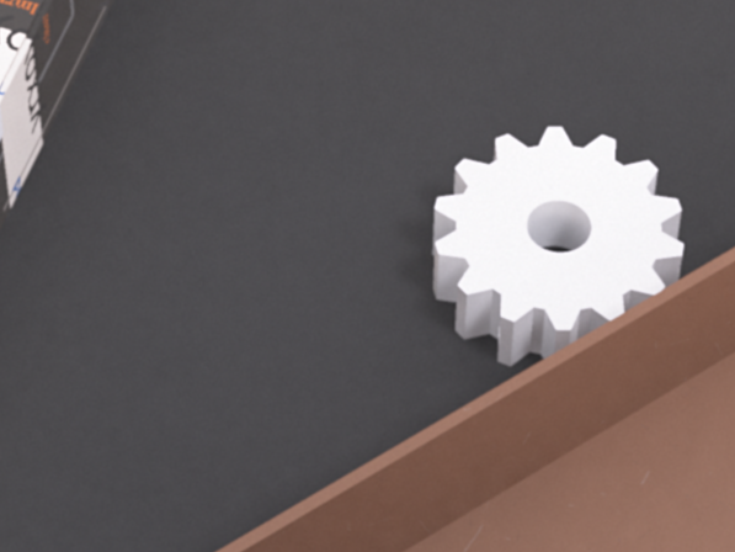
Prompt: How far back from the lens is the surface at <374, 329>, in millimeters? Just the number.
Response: 553

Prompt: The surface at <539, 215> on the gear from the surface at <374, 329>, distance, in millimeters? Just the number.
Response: 33

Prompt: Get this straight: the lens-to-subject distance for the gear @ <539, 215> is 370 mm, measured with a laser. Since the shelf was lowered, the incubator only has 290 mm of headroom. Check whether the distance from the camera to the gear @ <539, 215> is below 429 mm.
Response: yes

